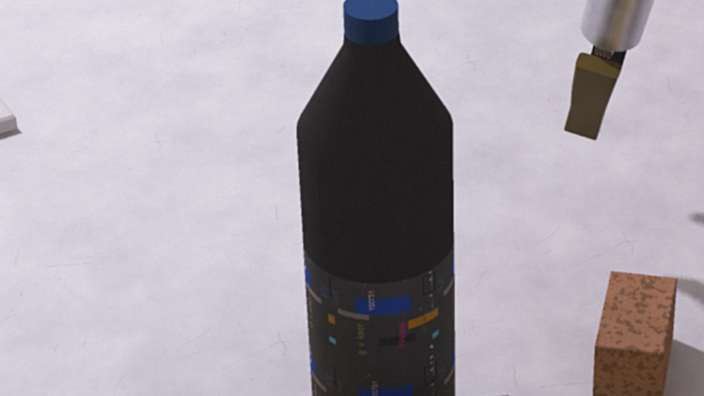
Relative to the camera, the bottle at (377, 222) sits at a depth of 1181 mm.
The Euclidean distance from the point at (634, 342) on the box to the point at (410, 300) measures 178 mm.
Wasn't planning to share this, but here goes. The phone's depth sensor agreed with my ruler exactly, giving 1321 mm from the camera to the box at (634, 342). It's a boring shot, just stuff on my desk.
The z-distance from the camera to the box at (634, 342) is 1321 mm.
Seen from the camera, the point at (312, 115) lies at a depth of 1179 mm.
